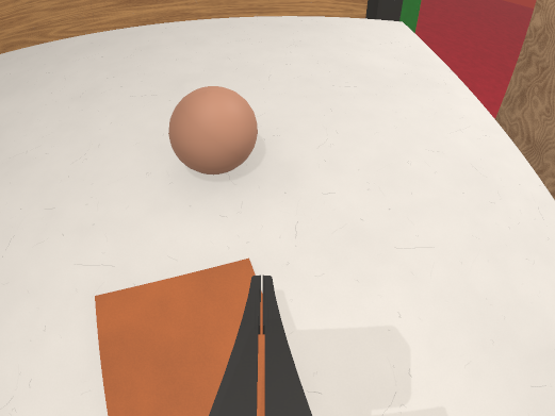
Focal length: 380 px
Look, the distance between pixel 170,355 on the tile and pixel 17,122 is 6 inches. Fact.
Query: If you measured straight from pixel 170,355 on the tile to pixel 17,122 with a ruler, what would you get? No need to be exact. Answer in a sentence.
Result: It comes to 6 inches.
